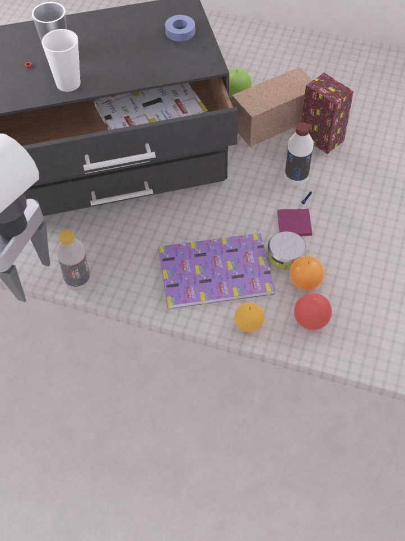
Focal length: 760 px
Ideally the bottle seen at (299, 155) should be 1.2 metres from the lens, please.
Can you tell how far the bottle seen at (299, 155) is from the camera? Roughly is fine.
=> Close to 1.7 metres.
